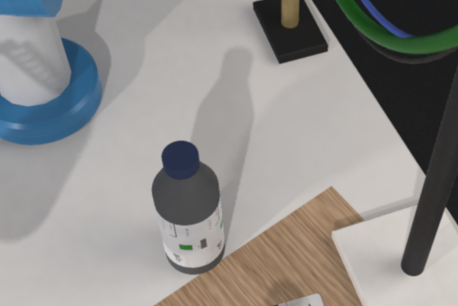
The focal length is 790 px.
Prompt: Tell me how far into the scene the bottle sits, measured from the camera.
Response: approx. 65.9 cm

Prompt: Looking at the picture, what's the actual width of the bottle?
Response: approx. 5.4 cm

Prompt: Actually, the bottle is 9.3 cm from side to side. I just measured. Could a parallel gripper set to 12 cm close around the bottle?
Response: yes

